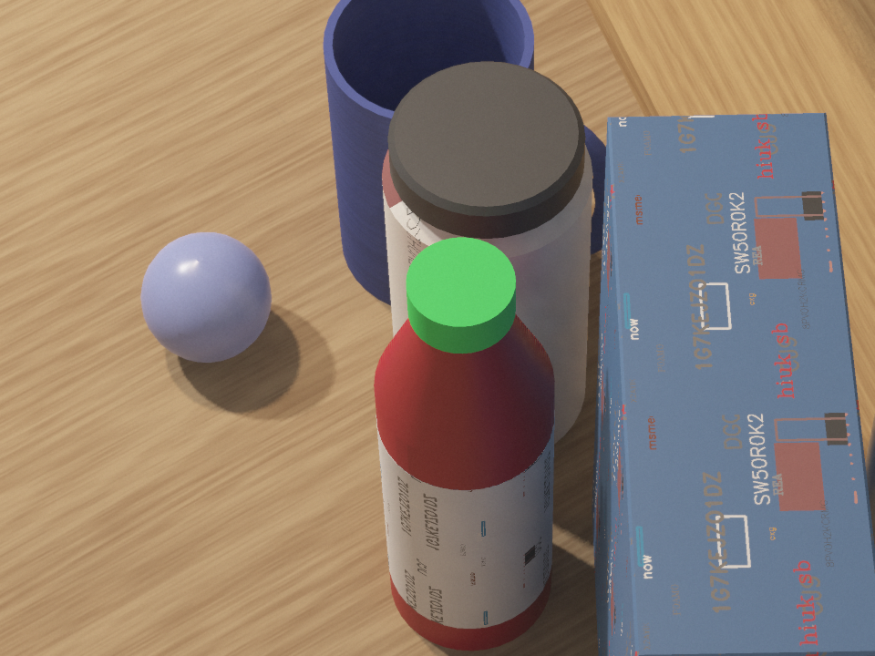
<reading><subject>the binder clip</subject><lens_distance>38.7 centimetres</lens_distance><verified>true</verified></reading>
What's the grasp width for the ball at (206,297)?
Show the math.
Depth ≈ 90.0 cm
Edges: (160, 343), (252, 251)
Size in pixels = √((252 - 160)² + (343 - 251)²) = 130 px
Focal length ≈ 2690 px
Physical size = depth × size in pixels / focal length = 90.0 × 130 / 2690 = 4.3 cm
